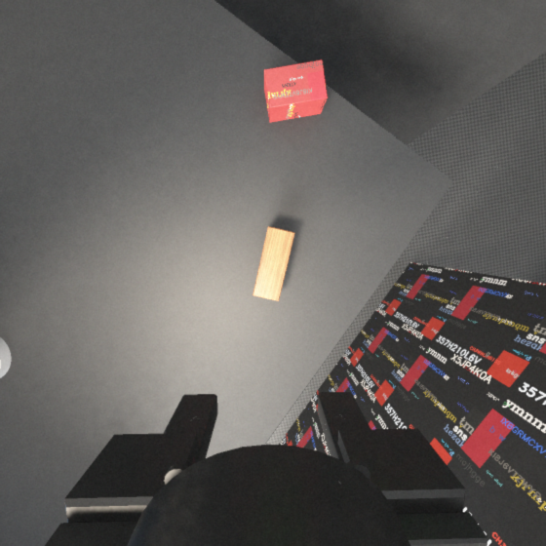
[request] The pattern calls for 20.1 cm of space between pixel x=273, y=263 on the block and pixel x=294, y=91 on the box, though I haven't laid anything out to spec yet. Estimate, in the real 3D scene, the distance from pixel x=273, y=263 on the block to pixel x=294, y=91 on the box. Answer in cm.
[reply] 22.7 cm.
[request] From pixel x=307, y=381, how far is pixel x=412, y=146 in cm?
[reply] 99.8 cm.
